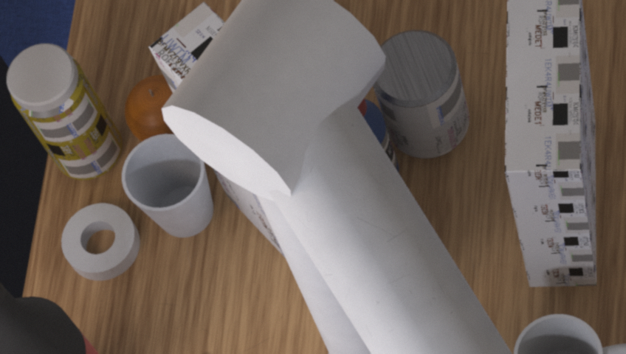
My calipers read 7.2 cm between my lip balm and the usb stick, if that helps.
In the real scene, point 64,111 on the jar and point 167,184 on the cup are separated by 13.3 cm, point to point.
